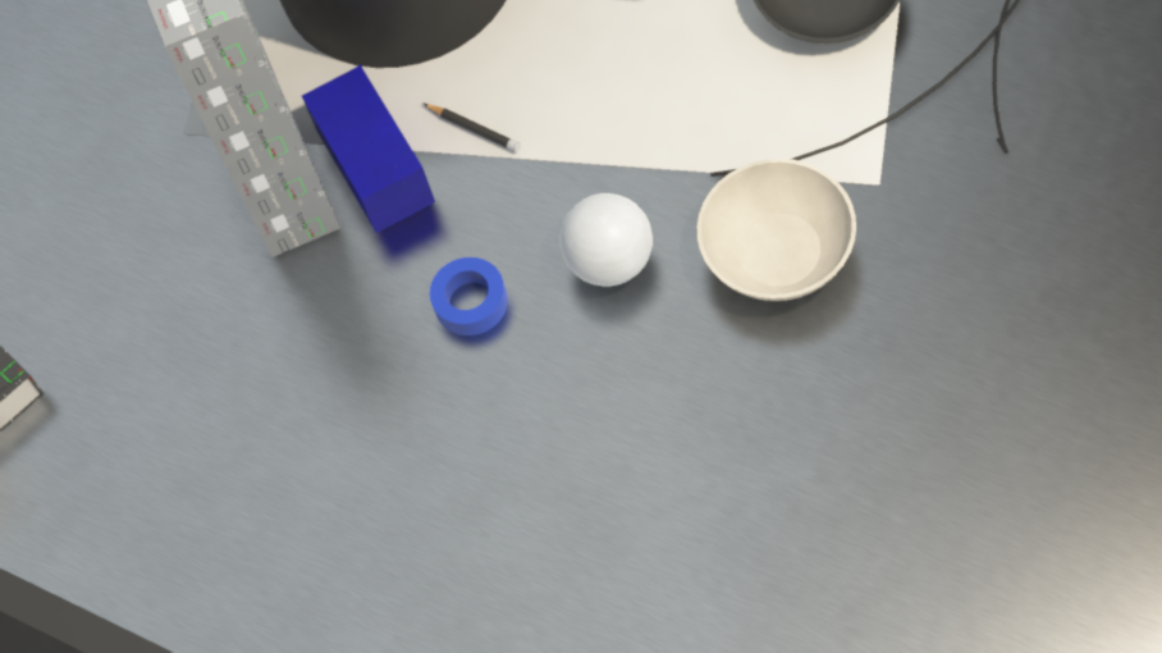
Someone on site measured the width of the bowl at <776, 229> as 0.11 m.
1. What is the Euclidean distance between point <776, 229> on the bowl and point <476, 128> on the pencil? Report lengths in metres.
0.24 m.
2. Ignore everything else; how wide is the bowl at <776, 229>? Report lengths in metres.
0.11 m.
